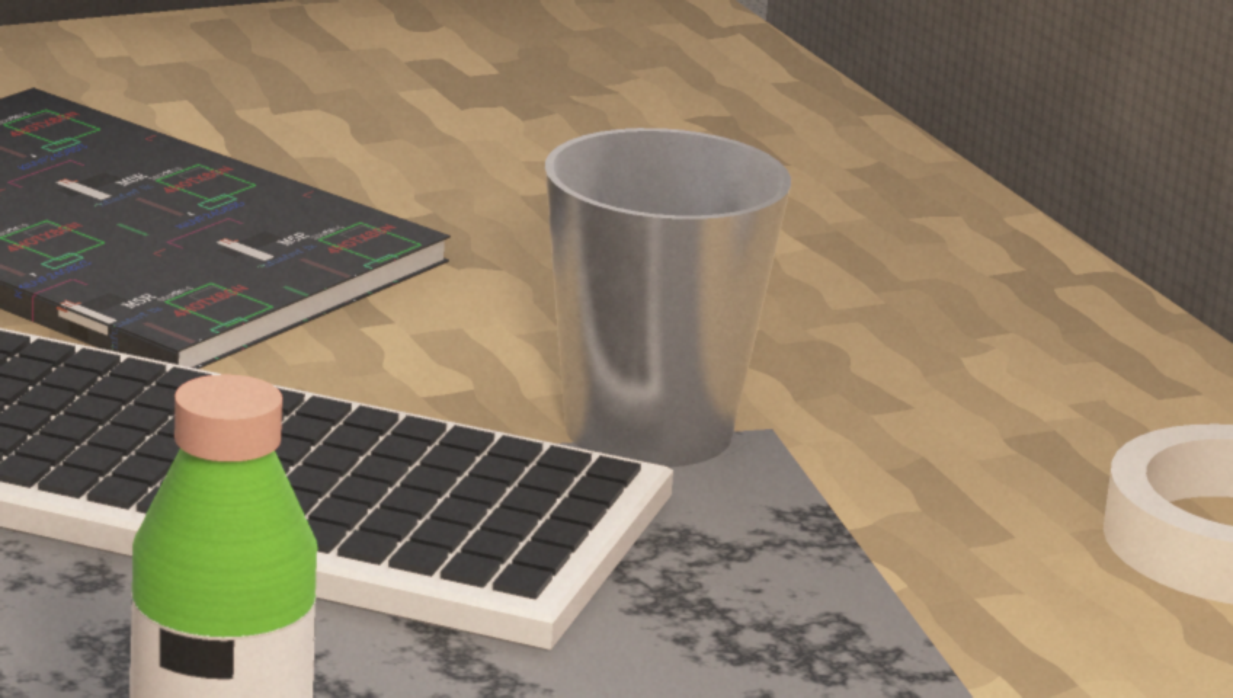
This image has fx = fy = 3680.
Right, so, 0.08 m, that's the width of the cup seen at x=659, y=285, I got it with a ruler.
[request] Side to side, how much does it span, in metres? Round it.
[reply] 0.08
